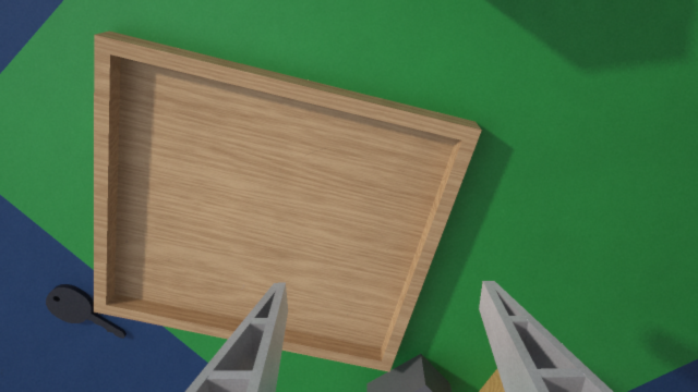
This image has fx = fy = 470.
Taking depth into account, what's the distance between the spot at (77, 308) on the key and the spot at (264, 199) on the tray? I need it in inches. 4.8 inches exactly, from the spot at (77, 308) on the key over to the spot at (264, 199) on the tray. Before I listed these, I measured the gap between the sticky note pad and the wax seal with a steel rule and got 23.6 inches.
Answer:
4.8
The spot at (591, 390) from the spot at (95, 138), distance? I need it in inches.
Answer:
7.7
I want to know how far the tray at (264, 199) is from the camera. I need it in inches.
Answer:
8.4
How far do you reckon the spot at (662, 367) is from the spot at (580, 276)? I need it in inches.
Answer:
3.2
